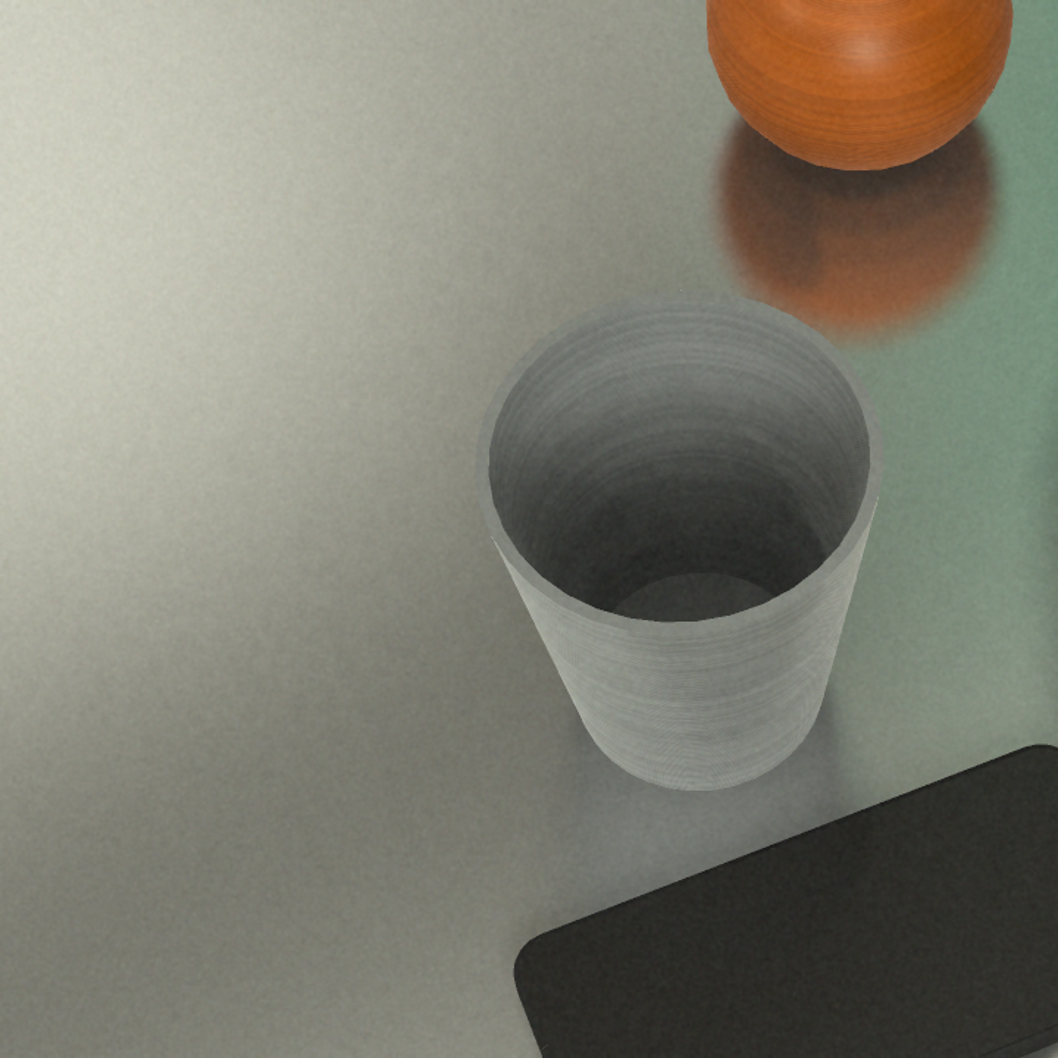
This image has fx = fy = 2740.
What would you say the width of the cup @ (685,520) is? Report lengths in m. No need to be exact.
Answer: about 0.09 m
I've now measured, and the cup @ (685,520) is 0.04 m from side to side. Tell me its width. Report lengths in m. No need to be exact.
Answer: 0.04 m
